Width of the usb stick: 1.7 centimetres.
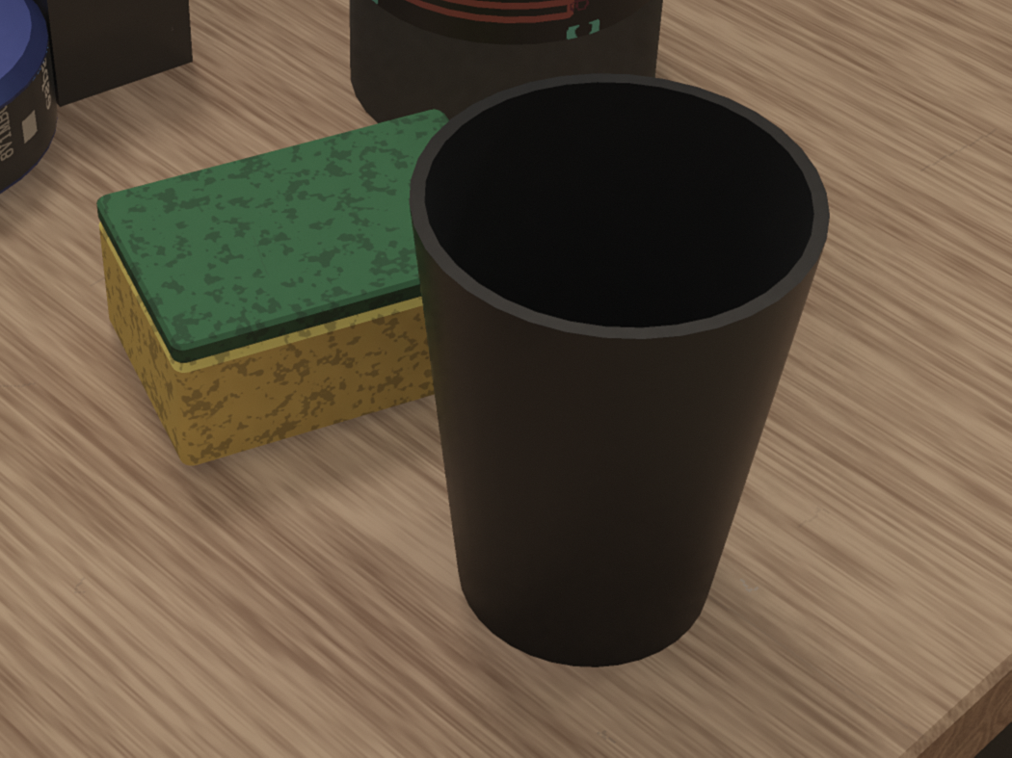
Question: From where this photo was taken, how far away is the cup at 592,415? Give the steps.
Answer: Physical size ≈ 7.3 cm
Opposite edges: (423, 308), (765, 421)
Apparent size = √((765 - 423)² + (421 - 308)²) = 360 px
Focal length ≈ 2290 px
Depth = focal length × physical size / apparent size = 2290 × 7.3 / 360 = 46.4 cm
